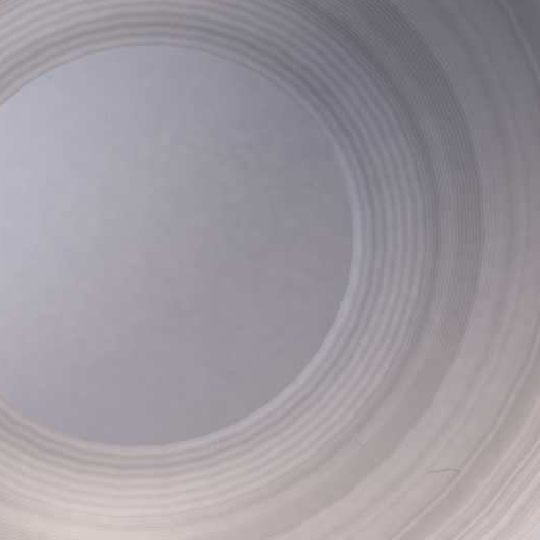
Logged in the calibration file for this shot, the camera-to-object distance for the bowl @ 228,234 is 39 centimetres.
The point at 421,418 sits 36.4 centimetres from the camera.
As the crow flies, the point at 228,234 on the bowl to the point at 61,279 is 3.5 centimetres.
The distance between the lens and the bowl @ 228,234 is 39 centimetres.
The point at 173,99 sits 39.9 centimetres from the camera.
